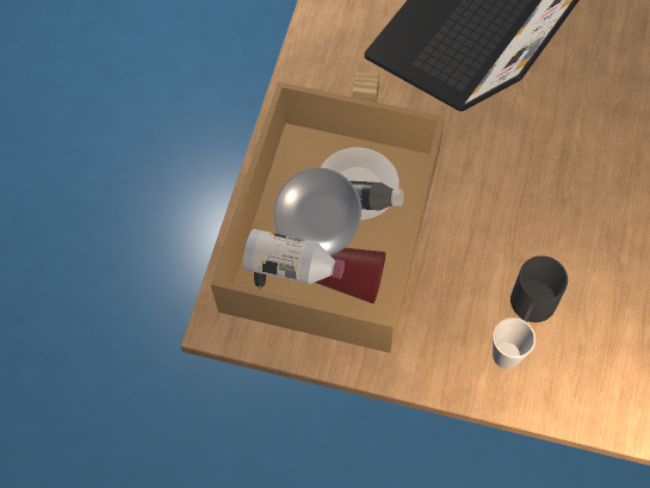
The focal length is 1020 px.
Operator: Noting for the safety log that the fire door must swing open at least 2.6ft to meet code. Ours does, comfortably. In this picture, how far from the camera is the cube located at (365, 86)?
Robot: Approx. 6.2ft.
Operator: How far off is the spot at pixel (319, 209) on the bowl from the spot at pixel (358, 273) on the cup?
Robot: Approx. 0.4ft.
